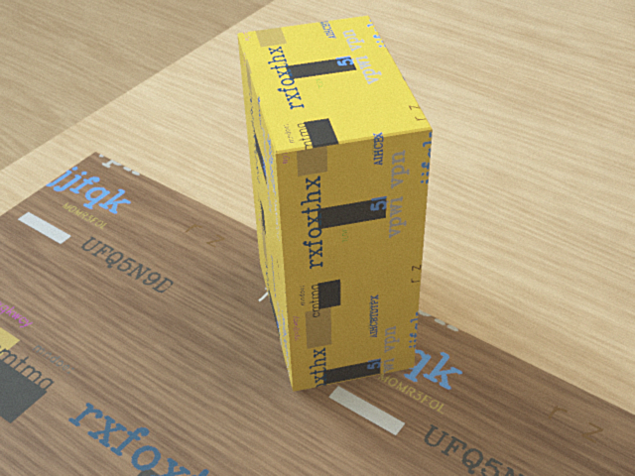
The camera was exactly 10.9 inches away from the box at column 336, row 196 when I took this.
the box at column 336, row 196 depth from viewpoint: 10.9 inches
